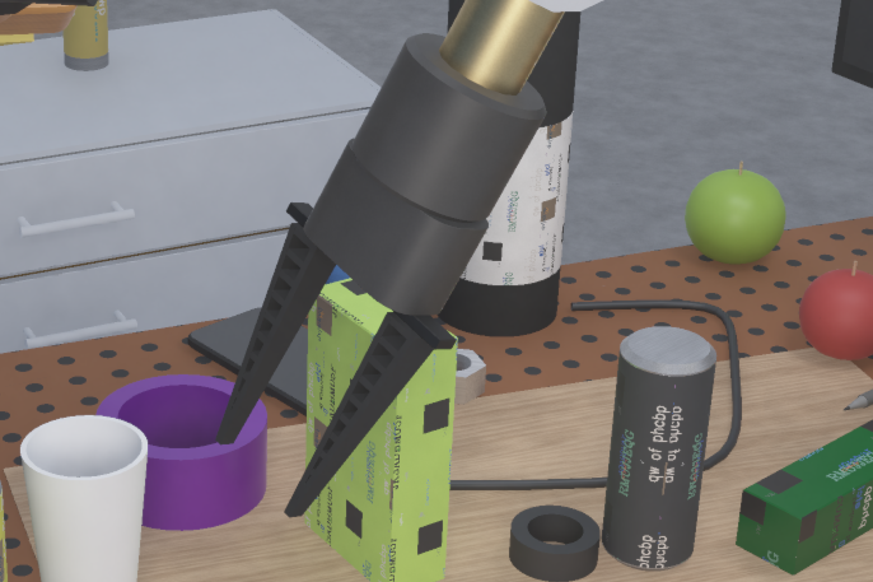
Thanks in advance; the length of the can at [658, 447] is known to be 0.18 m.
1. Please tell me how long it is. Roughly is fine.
0.18 m.
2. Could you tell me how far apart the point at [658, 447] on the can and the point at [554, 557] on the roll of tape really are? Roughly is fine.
Approx. 0.11 m.
